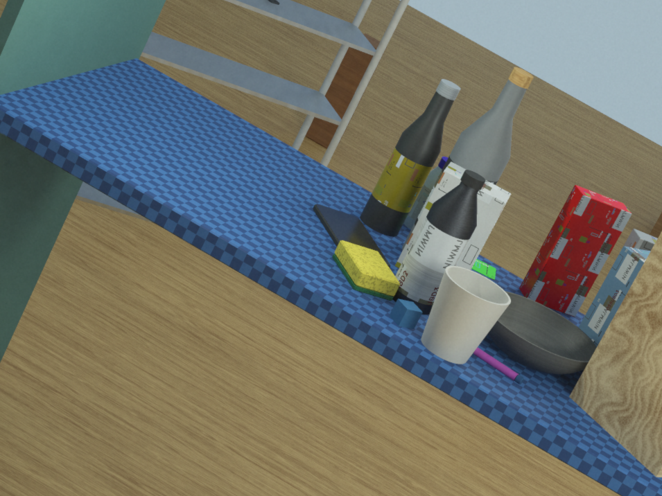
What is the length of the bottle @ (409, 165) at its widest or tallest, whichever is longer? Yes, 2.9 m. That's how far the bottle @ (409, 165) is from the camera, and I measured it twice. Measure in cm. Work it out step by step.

Distance from the camera = 290.0 cm (as stated)
Edge pixels: (376, 231), (451, 82)
Size in pixels = √((451 - 376)² + (231 - 82)²) = 167 px
Focal length ≈ 2100 px
Real size = distance from the camera × size in pixels / focal length = 290.0 × 167 / 2100 = 23.1 cm
